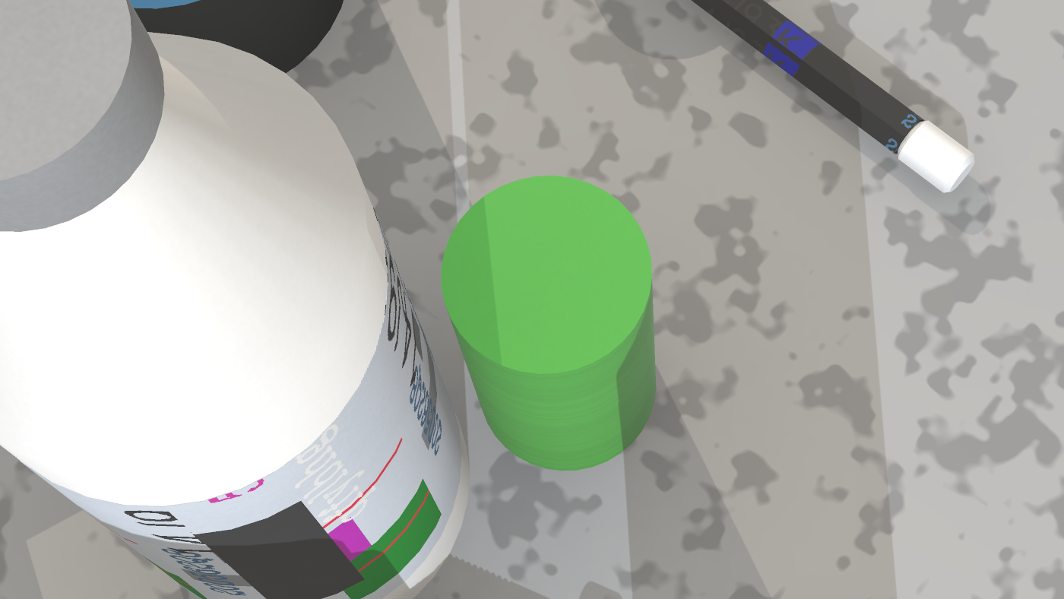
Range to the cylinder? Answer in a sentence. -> I'd estimate 30.5 centimeters.
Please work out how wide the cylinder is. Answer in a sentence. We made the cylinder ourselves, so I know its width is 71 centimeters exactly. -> About 3.3 centimeters, going by the photo. Is 71 centimeters a typo?
